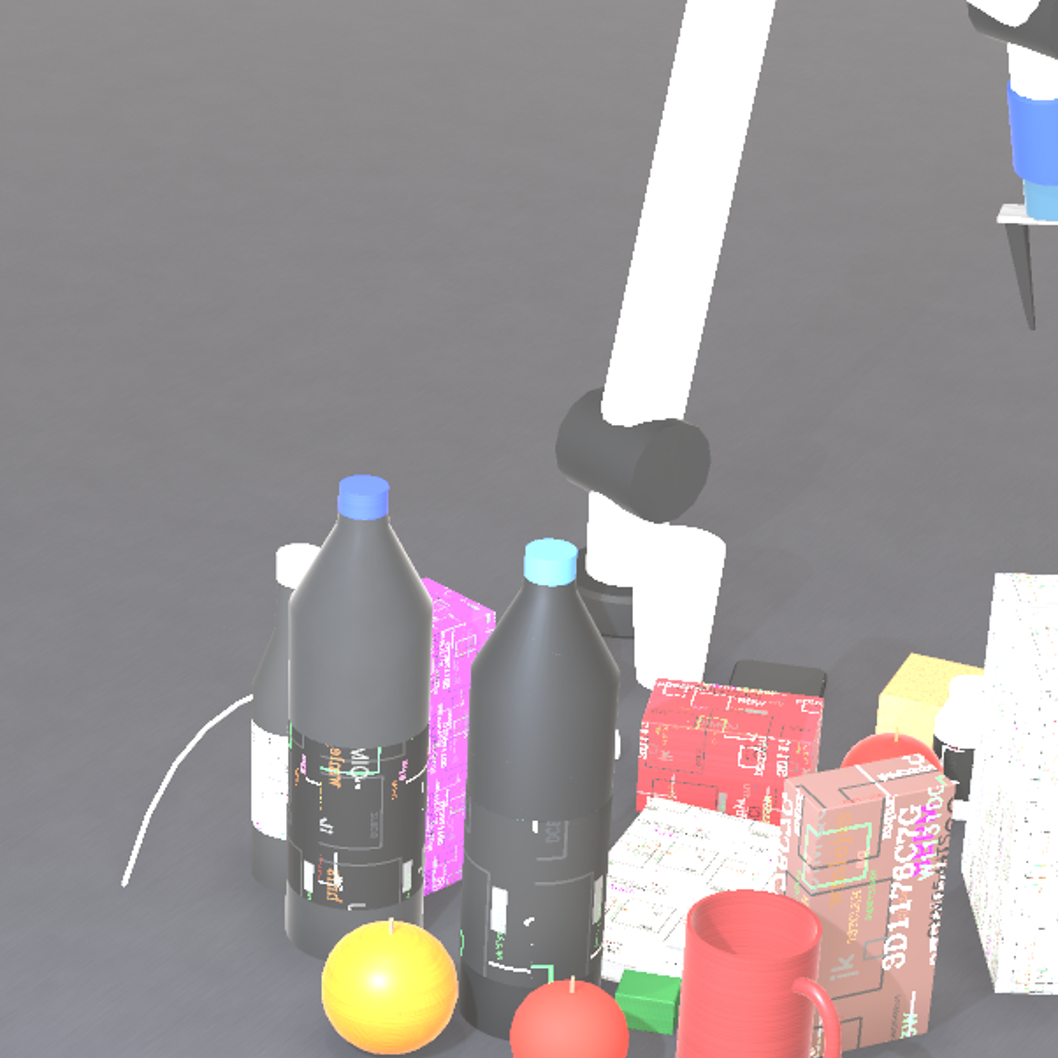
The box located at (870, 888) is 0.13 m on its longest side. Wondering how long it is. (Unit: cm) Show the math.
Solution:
Physical span = 13.0 cm (your figure)
No estimate is needed, so the answer is 13.0 cm.
